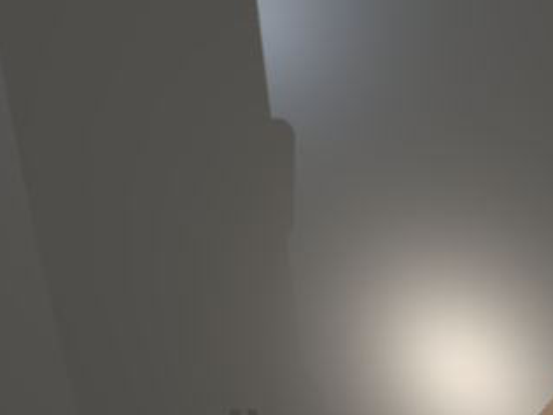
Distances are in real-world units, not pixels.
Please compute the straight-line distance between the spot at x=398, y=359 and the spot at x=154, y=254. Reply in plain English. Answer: Between the spot at x=398, y=359 and the spot at x=154, y=254, the distance is 9.8 centimetres.
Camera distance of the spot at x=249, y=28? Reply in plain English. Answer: The distance between the lens and the spot at x=249, y=28 is 18.4 centimetres.
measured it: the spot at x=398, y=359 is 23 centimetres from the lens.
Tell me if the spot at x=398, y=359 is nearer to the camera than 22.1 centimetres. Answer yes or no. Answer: No
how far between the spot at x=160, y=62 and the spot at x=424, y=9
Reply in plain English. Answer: From the spot at x=160, y=62 to the spot at x=424, y=9 it is 9.7 centimetres.
